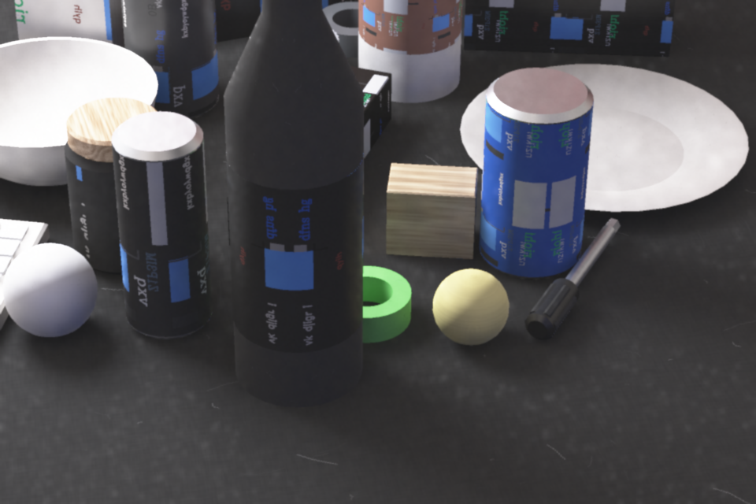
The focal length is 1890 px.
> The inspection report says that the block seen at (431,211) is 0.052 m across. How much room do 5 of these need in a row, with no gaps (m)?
0.26 m.
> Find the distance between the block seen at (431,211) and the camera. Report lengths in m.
Around 1.117 m.
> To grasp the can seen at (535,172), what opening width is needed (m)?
Around 0.06 m.
